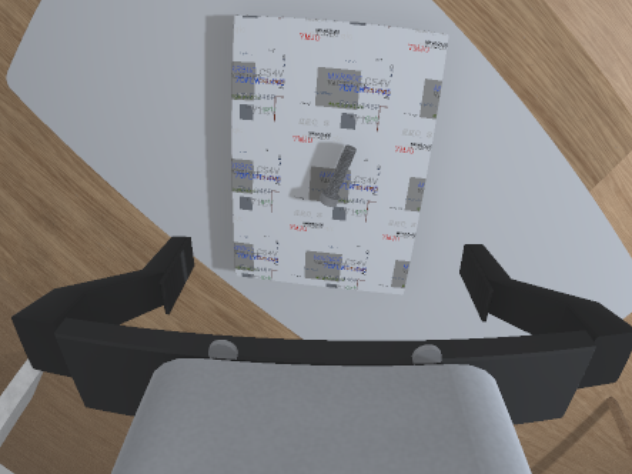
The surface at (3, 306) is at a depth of 1.727 metres.
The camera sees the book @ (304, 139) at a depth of 0.343 metres.
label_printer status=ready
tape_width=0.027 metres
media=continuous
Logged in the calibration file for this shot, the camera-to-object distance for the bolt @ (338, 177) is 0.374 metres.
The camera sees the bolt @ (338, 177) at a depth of 0.374 metres.
